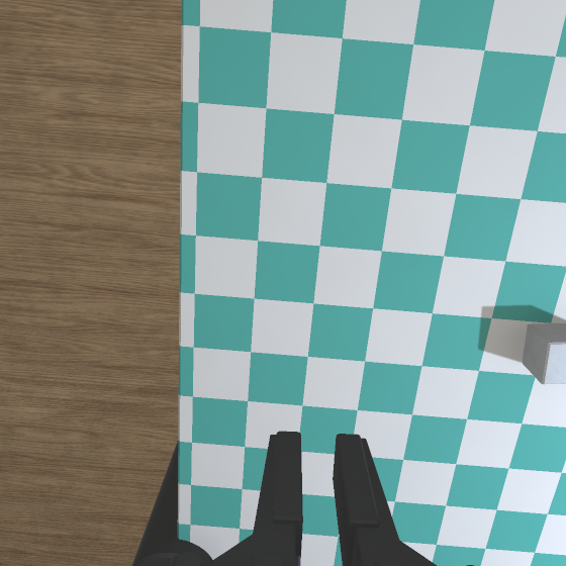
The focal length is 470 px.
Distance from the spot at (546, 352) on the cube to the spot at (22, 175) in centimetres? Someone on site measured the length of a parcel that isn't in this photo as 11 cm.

about 129.1 cm

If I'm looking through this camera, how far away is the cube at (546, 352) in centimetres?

about 37.2 cm

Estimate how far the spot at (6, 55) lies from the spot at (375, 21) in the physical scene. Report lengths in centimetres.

about 116.1 cm

